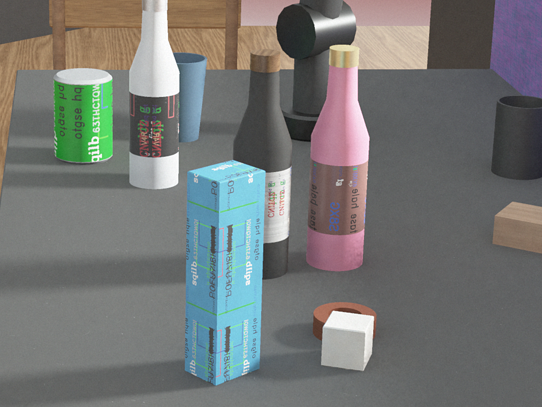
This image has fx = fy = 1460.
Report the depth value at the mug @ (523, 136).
About 1.84 m.
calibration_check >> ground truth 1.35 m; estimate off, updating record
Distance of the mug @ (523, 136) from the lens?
1.35 m.
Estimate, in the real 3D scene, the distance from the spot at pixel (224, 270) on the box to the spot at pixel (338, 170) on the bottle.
About 0.22 m.
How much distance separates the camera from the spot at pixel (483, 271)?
About 1.13 m.
